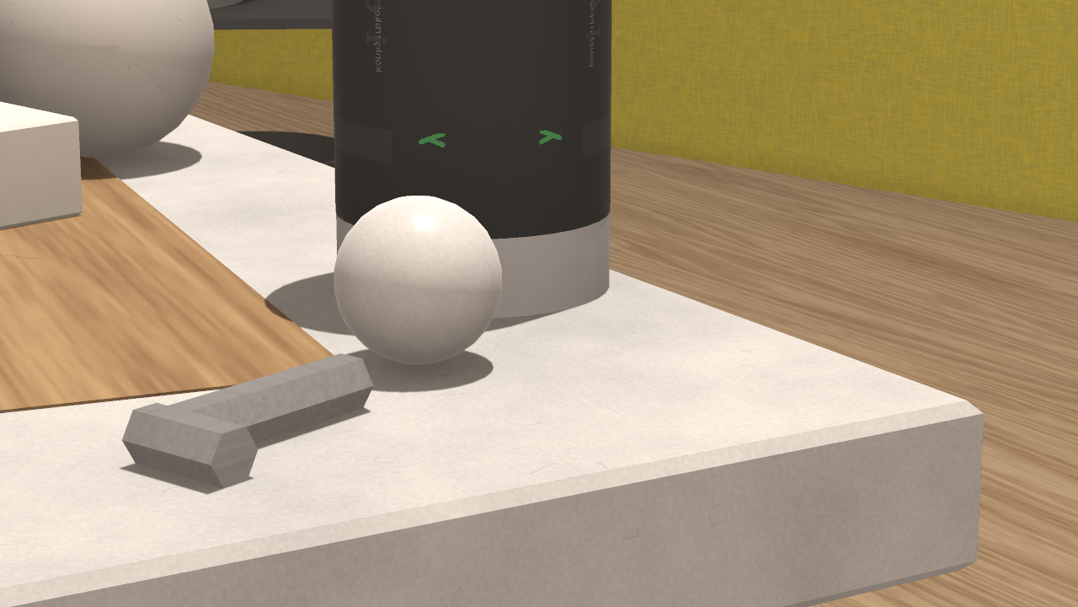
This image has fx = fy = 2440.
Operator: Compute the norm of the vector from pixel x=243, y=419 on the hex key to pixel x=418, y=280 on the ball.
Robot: around 4.5 cm
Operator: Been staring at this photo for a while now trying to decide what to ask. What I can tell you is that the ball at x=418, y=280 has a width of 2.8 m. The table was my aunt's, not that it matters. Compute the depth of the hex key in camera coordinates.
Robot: around 37 cm
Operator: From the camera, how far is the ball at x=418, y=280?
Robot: around 40.1 cm
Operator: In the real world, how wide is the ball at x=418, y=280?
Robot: I think there's been a mix-up: it looks like 2.8 cm, not 2.8 m.
